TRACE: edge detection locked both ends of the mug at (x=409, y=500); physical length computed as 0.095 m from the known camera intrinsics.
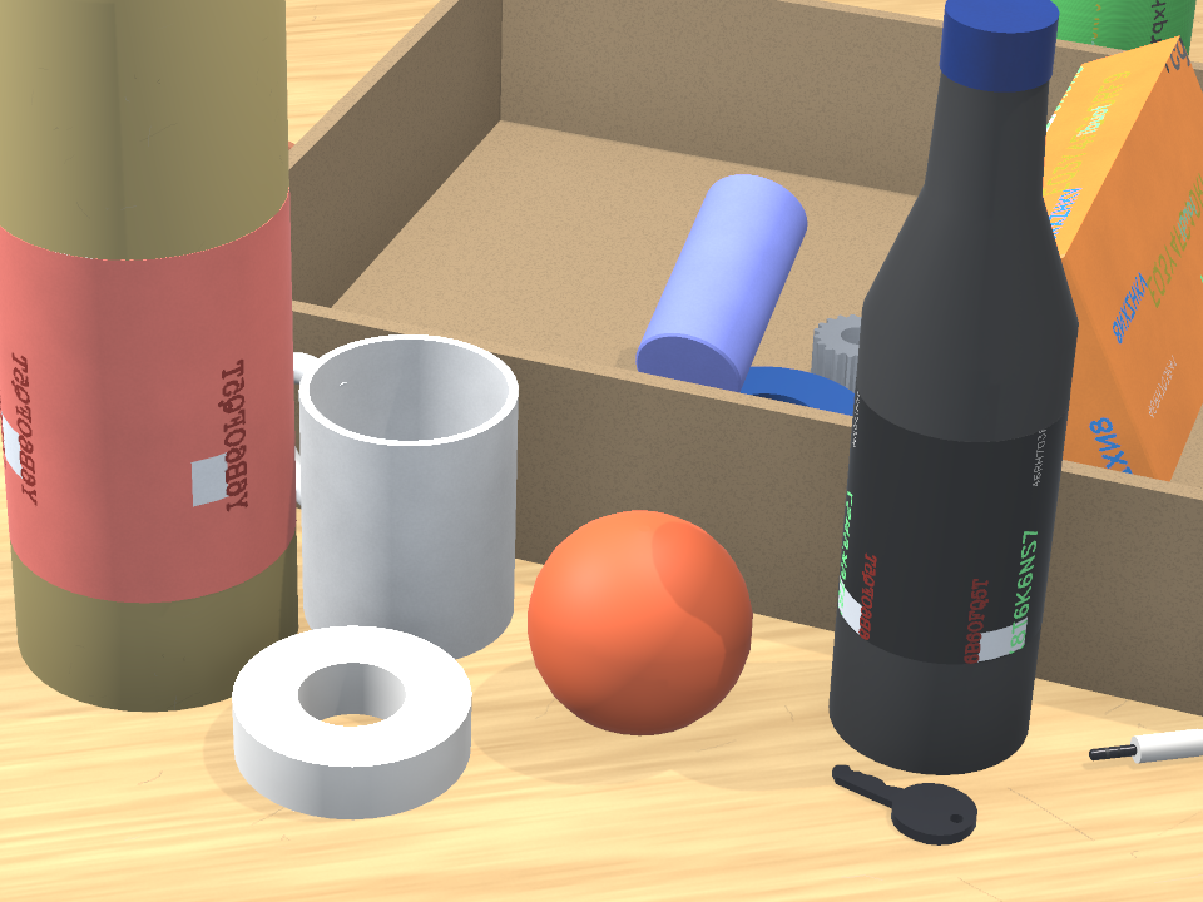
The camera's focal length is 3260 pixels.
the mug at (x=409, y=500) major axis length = 0.095 m
